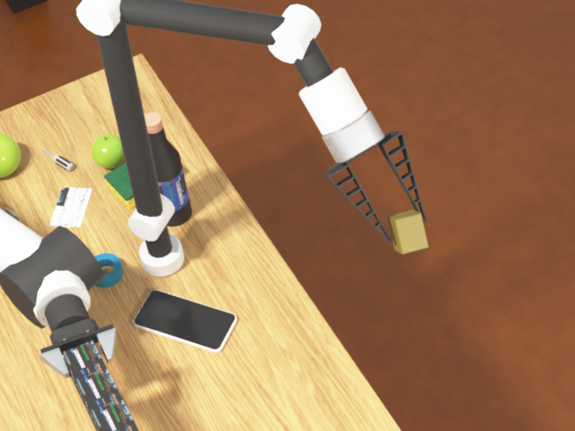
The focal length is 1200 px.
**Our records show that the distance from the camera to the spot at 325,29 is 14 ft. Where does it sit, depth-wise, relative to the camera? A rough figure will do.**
14 ft

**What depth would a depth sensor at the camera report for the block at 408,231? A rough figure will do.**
7 ft

